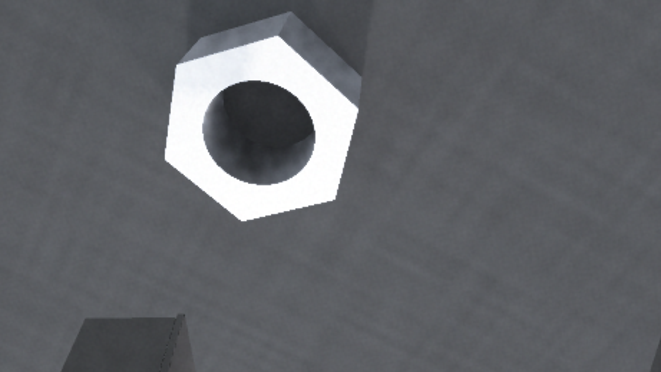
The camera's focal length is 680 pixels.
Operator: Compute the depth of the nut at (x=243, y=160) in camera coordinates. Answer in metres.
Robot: 0.133 m.
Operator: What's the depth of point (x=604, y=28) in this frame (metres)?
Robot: 0.125 m.
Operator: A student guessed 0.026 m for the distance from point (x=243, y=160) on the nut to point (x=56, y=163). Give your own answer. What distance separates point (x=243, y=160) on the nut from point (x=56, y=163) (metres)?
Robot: 0.044 m.
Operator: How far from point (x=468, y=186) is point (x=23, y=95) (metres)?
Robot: 0.093 m.
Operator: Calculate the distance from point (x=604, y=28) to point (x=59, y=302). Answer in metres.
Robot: 0.135 m.
